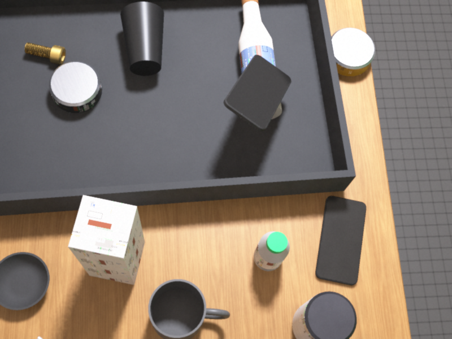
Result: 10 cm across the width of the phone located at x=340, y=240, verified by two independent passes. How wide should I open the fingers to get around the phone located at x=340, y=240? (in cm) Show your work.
Real size = 10.0 cm (given)
So the width is 10.0 cm.
